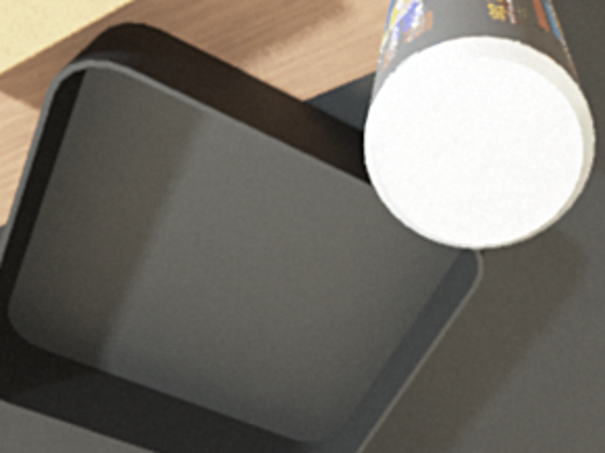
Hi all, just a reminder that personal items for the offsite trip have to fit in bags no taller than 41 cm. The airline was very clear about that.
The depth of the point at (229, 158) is 38 cm.
